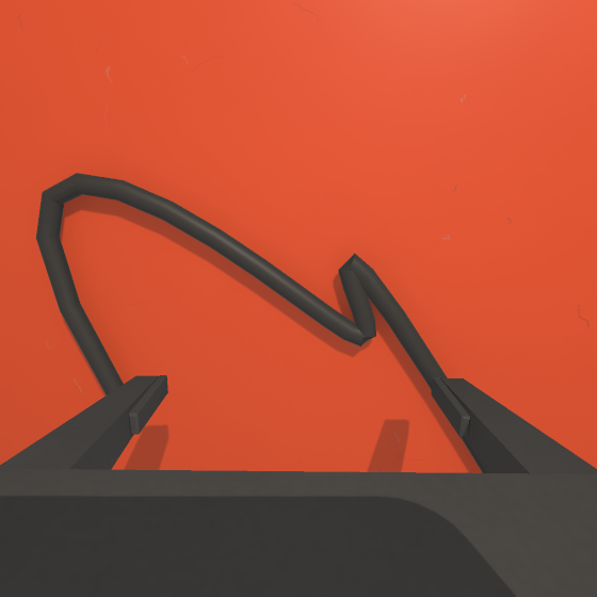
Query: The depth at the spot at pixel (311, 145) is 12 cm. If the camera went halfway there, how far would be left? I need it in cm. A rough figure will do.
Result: 6 cm
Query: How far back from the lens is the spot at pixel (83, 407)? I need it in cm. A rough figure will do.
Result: 15 cm
